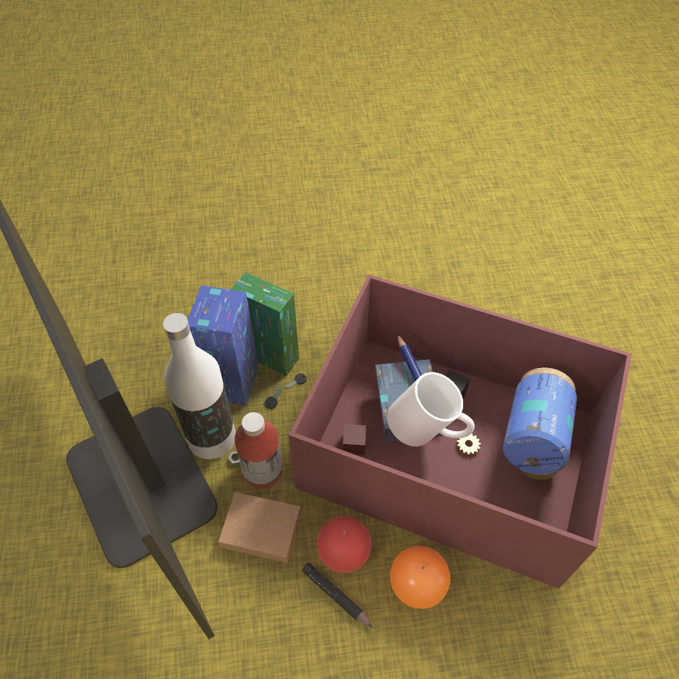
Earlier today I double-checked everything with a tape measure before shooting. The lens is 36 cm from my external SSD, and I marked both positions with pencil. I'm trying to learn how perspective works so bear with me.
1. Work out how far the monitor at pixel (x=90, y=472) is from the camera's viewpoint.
Approx. 103 cm
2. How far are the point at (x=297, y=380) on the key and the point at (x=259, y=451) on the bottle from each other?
Approx. 21.9 cm
